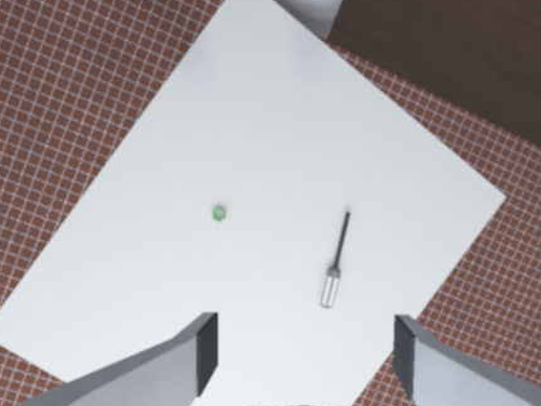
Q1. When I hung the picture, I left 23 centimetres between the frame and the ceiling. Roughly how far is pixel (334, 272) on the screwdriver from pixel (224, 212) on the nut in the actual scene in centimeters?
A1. Approx. 12.7 centimetres

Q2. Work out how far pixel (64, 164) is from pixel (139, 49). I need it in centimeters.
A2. Approx. 13 centimetres

